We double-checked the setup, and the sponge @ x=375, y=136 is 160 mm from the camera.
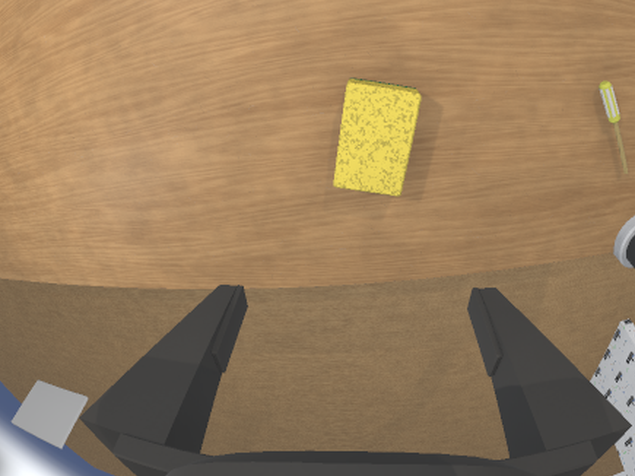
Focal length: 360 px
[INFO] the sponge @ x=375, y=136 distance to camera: 160 mm.
